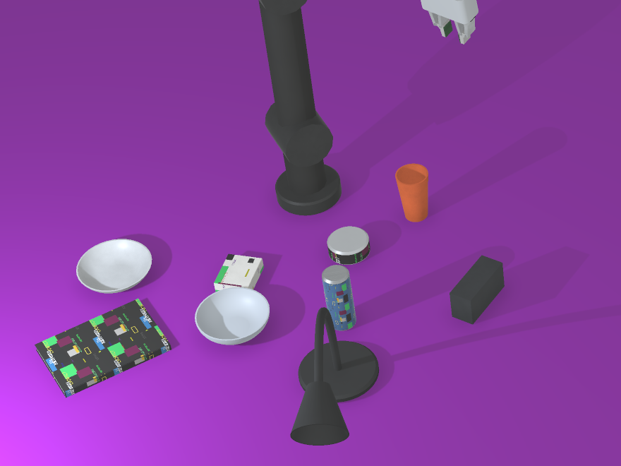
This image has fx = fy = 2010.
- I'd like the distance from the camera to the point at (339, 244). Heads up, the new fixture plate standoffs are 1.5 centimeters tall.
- Somewhere near 405 centimeters.
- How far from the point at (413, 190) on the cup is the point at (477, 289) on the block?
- That's roughly 30 centimeters.
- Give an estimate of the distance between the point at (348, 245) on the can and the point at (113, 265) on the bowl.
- approx 49 centimeters
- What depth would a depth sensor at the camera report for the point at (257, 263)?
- Maybe 405 centimeters.
